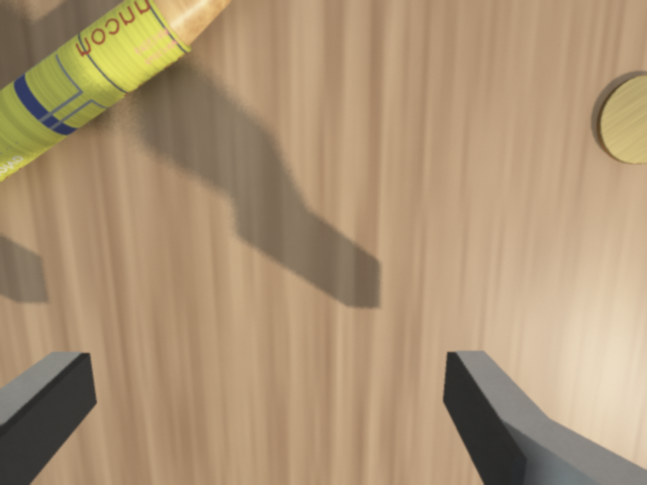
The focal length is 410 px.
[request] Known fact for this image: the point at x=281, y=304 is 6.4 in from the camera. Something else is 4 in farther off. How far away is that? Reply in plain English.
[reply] That comes to 10.4 in.
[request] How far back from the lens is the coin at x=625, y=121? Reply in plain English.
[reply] The camera is 5.7 in from the coin at x=625, y=121.
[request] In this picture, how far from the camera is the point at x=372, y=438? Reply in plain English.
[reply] Depth: 6.9 in.
